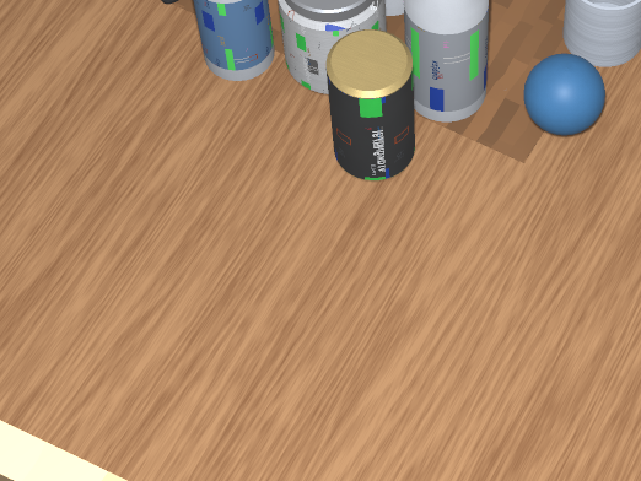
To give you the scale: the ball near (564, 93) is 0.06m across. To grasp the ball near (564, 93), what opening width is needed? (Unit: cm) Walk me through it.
Real size = 6.0 cm (given)
So the width is 6.0 cm.
